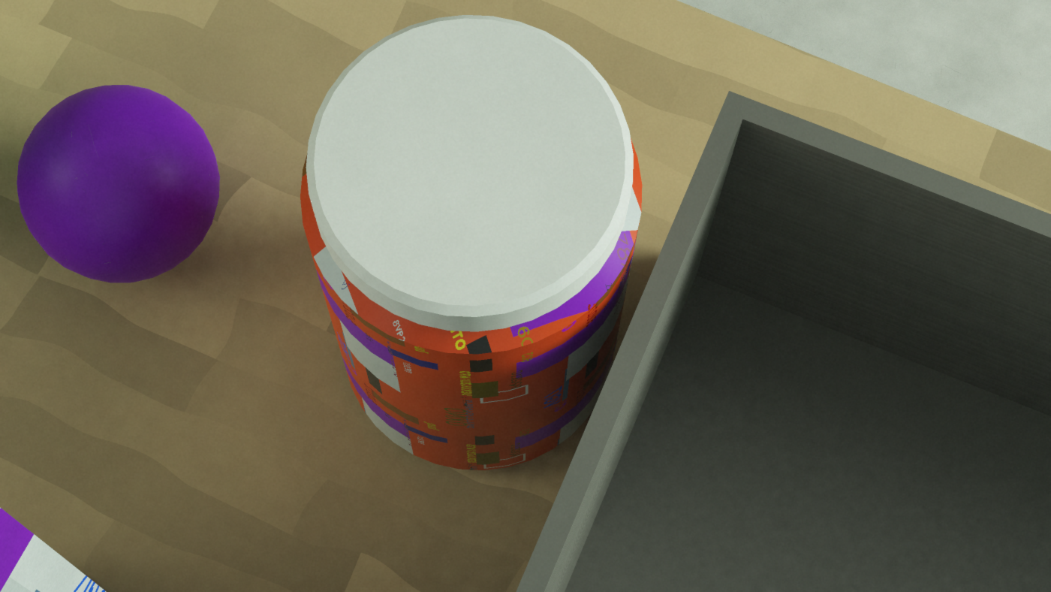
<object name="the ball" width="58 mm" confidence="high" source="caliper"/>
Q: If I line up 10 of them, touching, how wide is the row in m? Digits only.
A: 0.58
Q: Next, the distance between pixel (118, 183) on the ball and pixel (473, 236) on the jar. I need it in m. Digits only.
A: 0.144
